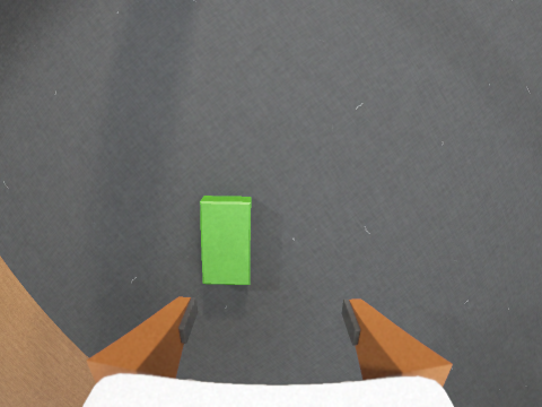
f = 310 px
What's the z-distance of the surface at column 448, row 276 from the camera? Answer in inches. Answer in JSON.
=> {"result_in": 8.8}
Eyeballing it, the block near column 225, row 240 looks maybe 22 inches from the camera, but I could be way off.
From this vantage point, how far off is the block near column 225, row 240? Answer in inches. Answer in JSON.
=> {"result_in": 7.2}
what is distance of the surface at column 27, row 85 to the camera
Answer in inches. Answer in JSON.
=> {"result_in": 6.6}
